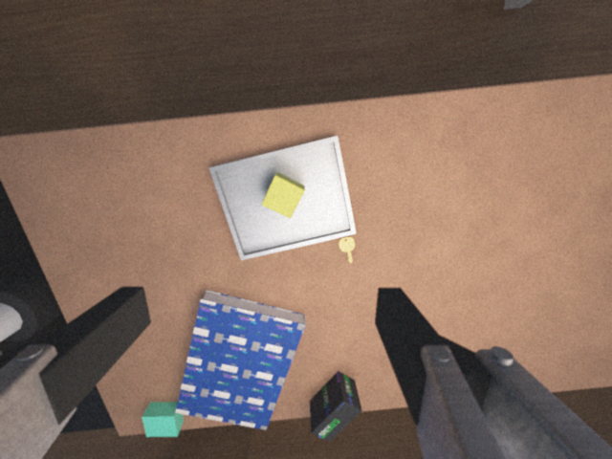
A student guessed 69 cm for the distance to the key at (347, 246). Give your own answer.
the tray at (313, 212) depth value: 37.4 cm
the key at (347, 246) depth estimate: 39.2 cm
